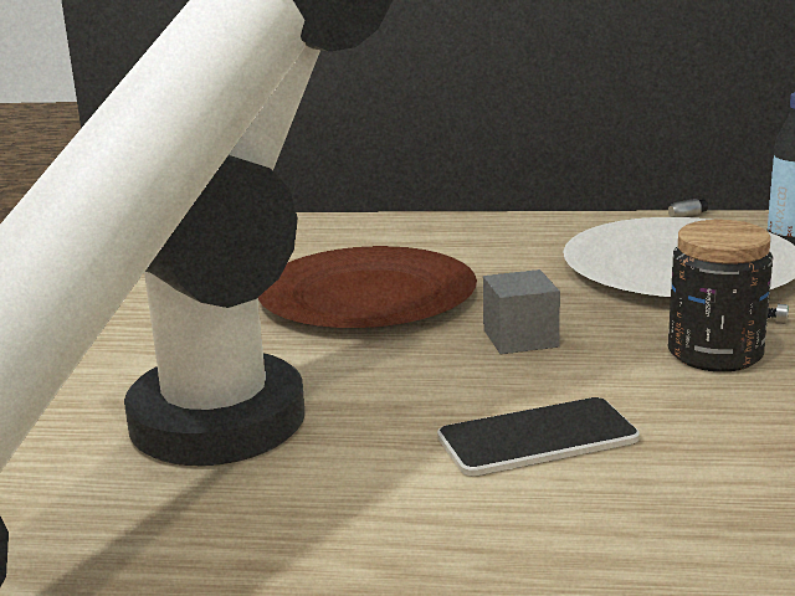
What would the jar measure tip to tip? About 13.2 cm
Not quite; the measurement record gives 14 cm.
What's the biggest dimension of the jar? 14 cm
